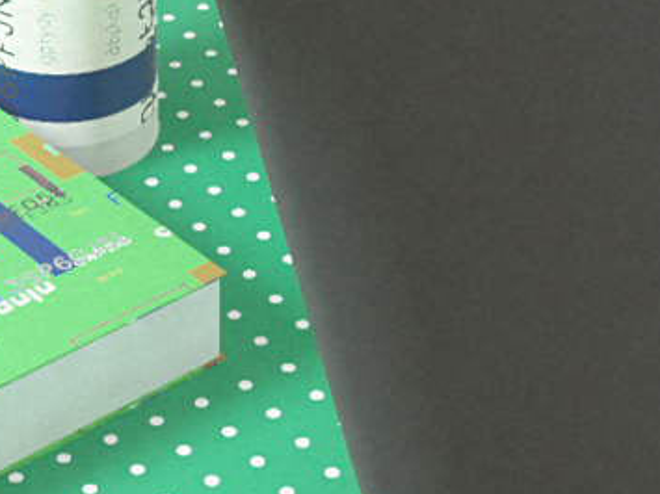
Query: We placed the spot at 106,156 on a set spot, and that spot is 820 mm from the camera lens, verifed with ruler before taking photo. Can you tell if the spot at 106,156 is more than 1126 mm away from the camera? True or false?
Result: false
